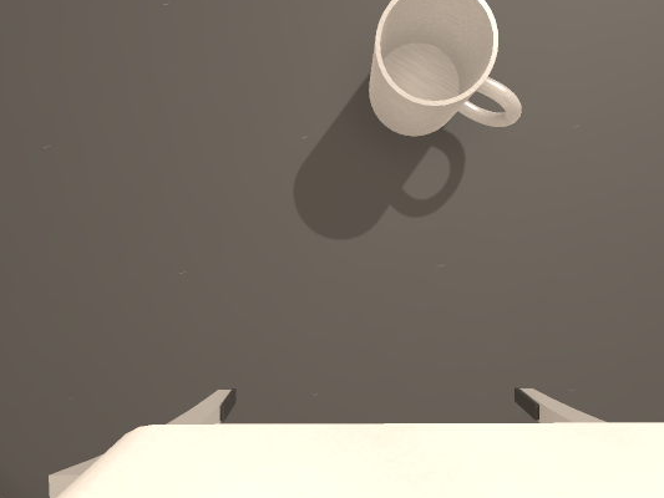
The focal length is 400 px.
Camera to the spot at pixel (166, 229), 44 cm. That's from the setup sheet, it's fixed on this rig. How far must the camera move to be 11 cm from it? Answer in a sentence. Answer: That comes to 33 cm.
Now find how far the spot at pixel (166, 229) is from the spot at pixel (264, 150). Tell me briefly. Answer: Straight line: 13.9 cm.
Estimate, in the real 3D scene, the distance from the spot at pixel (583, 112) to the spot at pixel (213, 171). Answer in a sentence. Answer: I get 39.3 cm.
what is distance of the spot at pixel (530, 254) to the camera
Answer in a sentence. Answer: The depth is 42.4 cm.
